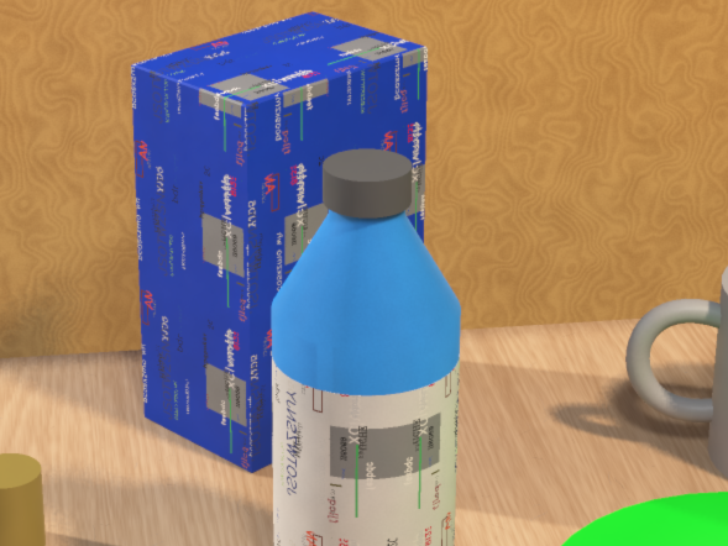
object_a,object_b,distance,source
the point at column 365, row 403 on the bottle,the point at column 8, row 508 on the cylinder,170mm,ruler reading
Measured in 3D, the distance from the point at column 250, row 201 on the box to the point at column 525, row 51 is 318mm.
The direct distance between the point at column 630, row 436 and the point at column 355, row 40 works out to 211mm.
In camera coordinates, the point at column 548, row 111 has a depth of 1136mm.
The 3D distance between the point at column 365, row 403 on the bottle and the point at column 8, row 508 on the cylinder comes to 170mm.
